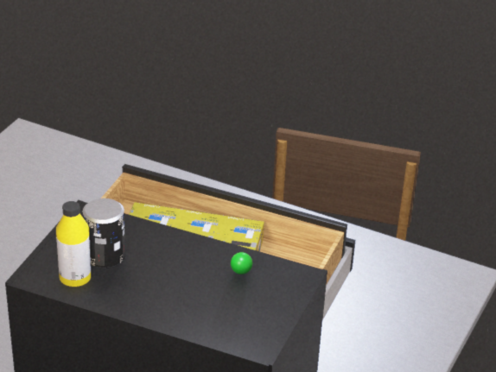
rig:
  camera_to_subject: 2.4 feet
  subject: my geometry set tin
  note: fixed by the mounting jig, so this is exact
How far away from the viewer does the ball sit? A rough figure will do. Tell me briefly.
Roughly 8 feet from the viewpoint.

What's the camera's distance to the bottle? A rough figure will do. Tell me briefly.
Its depth is about 7 feet.

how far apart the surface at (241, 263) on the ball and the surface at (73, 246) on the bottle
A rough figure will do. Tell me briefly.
That's roughly 1 foot.

